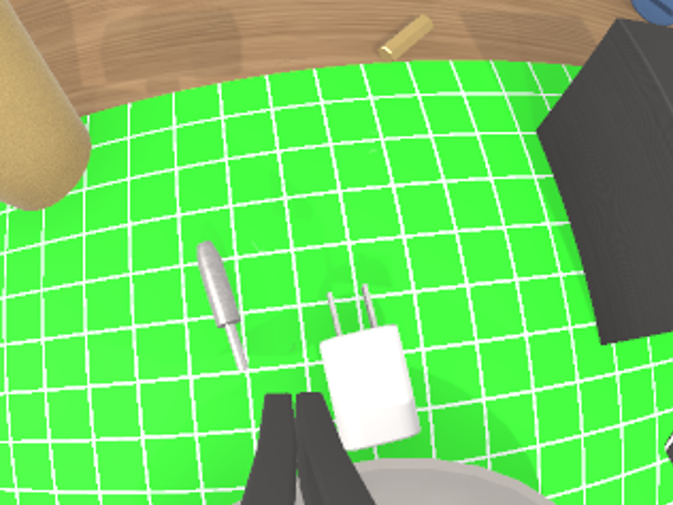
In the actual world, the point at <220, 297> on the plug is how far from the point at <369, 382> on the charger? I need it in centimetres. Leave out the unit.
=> 6.1
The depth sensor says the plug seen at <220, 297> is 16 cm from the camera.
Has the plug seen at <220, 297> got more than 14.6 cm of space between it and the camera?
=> Yep.
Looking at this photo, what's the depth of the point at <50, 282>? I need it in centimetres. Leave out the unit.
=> 16.8
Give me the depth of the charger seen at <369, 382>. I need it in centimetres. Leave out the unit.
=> 14.3
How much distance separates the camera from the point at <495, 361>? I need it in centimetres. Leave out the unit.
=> 16.7
